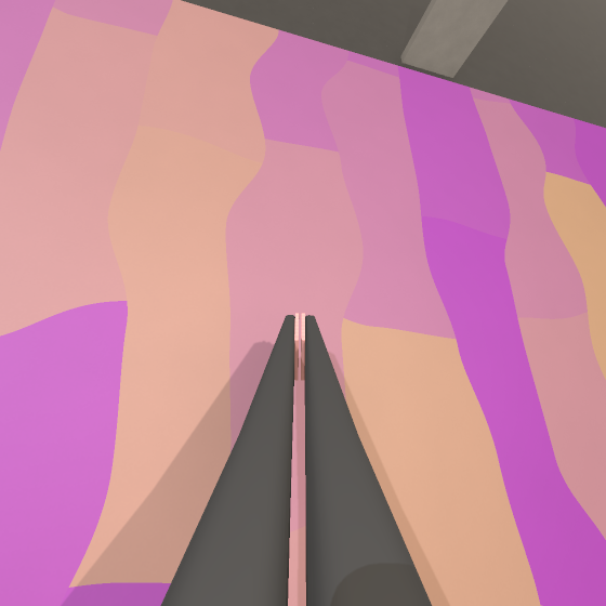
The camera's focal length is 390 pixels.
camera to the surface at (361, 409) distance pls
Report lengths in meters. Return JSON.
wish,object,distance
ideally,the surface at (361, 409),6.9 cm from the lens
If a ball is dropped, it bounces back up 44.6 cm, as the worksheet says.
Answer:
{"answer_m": 0.144}
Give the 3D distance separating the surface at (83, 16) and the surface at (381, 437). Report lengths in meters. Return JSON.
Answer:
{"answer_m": 0.227}
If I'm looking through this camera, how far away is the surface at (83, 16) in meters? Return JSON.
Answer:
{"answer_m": 0.179}
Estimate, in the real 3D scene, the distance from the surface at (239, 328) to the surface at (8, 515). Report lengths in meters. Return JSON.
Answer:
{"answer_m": 0.082}
